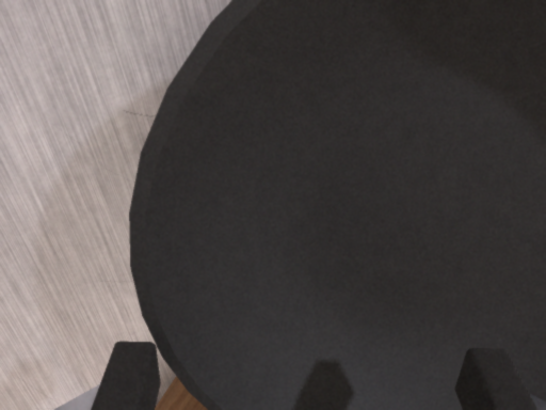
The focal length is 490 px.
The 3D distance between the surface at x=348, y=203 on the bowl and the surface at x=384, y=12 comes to 2 inches.
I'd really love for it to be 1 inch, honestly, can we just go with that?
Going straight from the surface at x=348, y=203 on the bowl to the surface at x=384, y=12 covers 2 inches.
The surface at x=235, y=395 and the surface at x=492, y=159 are 3 inches apart.
